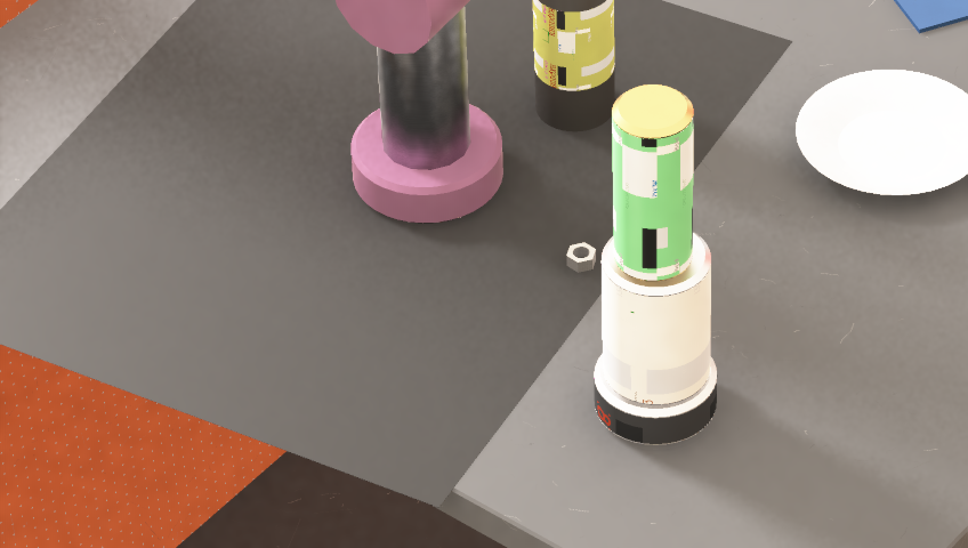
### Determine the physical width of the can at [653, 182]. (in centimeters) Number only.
5

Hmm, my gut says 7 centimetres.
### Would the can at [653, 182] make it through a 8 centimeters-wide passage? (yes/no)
yes

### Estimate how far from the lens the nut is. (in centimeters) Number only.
296

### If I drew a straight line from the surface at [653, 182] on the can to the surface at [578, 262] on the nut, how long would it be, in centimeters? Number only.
29

